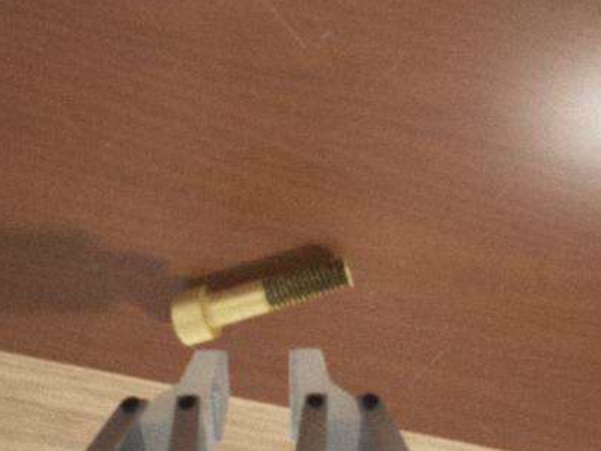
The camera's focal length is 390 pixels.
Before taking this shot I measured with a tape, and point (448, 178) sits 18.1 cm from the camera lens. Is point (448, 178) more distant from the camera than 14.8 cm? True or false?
true
